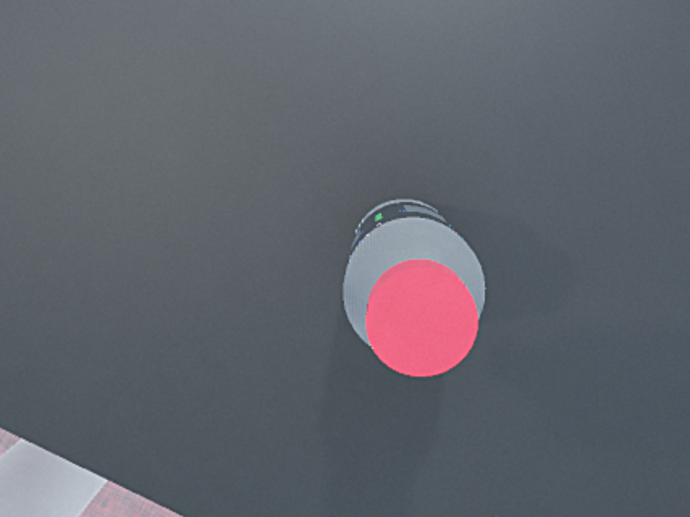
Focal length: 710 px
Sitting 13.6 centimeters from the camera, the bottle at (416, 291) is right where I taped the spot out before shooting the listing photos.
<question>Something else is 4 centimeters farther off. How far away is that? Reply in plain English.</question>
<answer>It works out to 17.6 centimeters.</answer>
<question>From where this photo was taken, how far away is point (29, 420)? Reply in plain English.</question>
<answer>The distance from the camera to point (29, 420) is 24.1 centimeters.</answer>
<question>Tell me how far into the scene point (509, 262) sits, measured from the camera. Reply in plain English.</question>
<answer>The distance between the lens and point (509, 262) is 22.6 centimeters.</answer>
